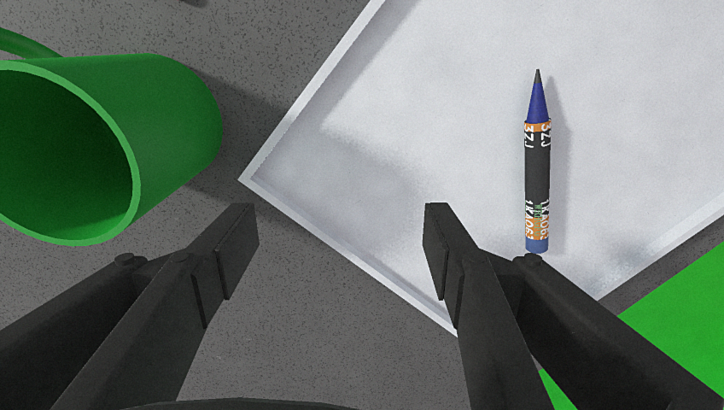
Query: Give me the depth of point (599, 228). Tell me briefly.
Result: Approximately 228 mm.
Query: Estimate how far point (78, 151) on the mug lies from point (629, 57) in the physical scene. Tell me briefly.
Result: I'd say 296 mm.
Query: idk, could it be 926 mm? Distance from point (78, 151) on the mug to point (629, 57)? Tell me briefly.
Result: My estimate is 296 mm.
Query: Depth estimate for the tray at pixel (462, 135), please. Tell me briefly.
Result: It's 204 mm away.
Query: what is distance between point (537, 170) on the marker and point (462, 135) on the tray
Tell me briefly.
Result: 46 mm or so.
